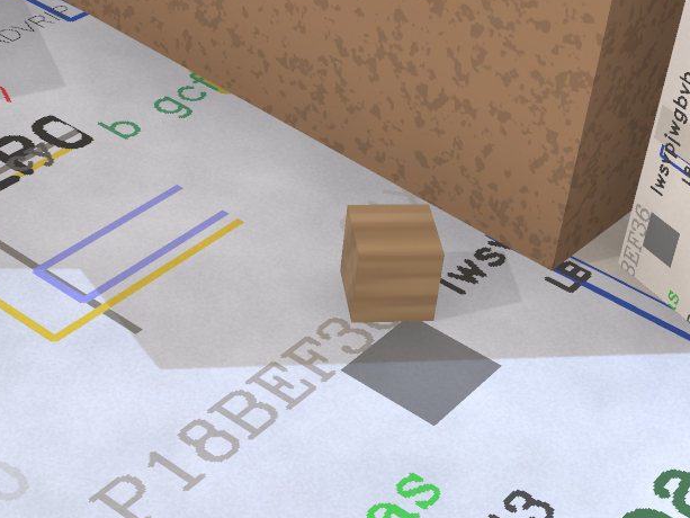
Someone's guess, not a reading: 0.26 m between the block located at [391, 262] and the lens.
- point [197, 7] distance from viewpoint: 0.42 m.
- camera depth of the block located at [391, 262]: 0.34 m.
